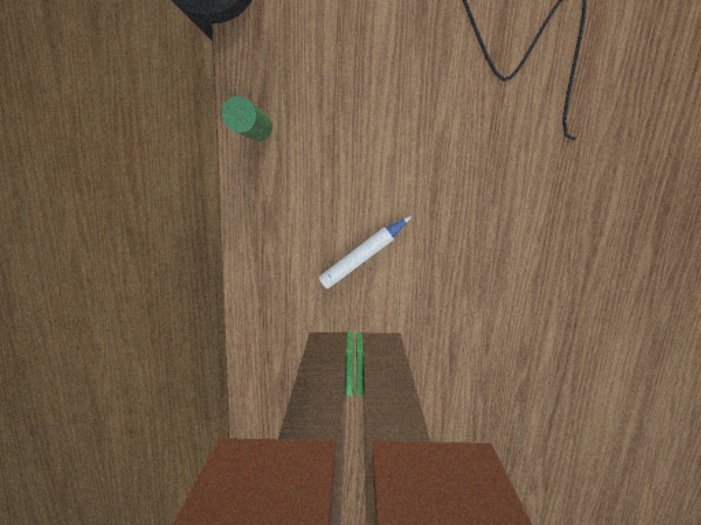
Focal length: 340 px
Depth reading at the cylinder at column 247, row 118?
0.272 m
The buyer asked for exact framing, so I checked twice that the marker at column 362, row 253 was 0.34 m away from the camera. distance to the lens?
0.34 m
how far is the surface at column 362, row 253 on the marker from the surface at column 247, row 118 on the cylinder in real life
0.16 m
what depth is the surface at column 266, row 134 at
0.32 m
